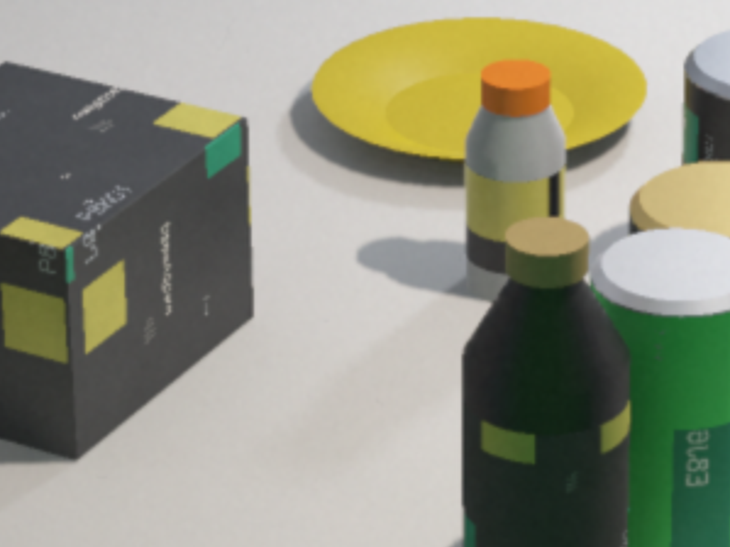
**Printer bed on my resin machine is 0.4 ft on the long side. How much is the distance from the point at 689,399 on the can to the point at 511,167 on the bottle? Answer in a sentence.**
The point at 689,399 on the can and the point at 511,167 on the bottle are 0.8 ft apart.

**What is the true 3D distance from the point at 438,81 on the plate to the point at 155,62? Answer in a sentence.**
The segment joining the point at 438,81 on the plate and the point at 155,62 has a length of 0.5 ft.

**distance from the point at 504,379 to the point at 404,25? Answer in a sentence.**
The direct distance between the point at 504,379 and the point at 404,25 works out to 1.8 ft.

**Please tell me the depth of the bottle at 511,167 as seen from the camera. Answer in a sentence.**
The camera is separated from the bottle at 511,167 by 5.4 ft.

